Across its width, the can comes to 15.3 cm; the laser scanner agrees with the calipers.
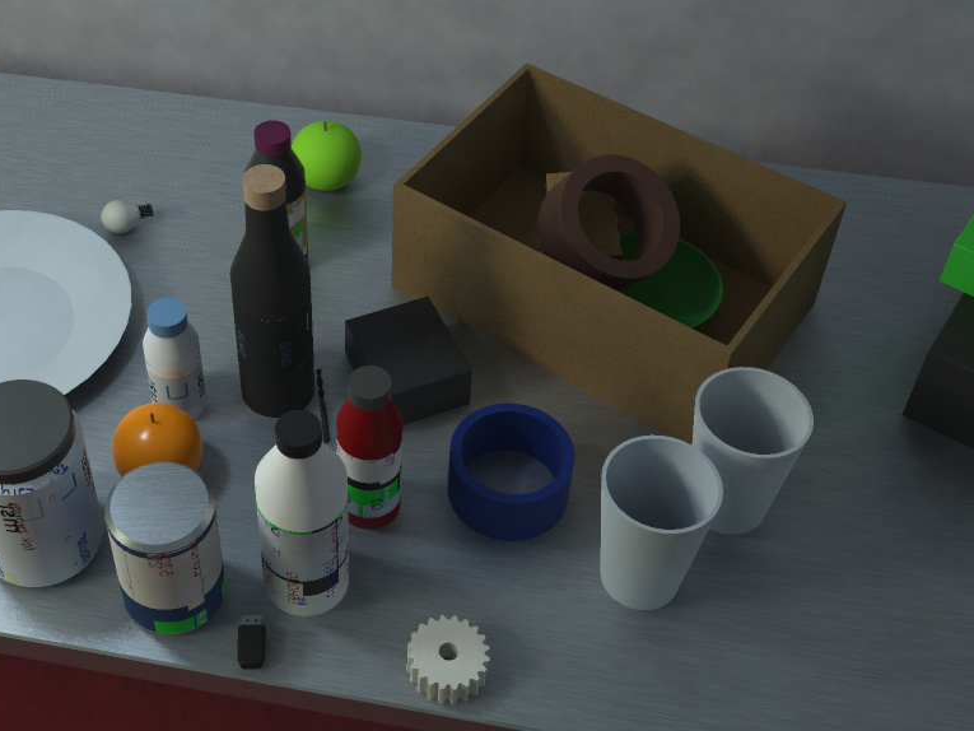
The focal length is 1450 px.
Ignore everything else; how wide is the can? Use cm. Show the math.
Physical size ≈ 15.3 cm (given)
There's nothing to calculate: the width is 15.3 cm.
